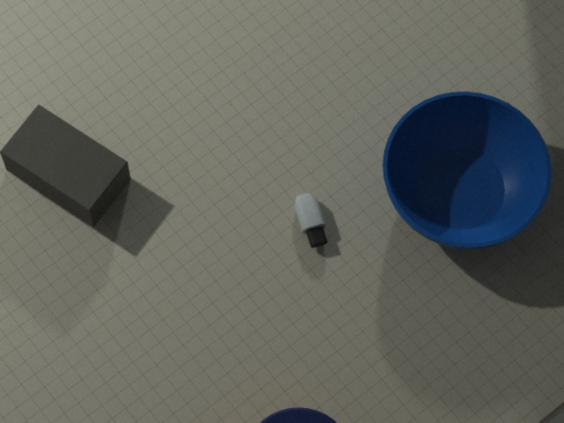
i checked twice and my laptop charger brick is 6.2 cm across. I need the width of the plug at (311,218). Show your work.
Depth ≈ 115.2 cm
Edge pixels: (299, 223), (323, 216)
Span in the image = √((323 − 299)² + (223 − 216)²) = 25 px
Focal length ≈ 1620 px
Physical span = depth × span in the image / focal length = 115.2 × 25 / 1620 = 1.8 cm
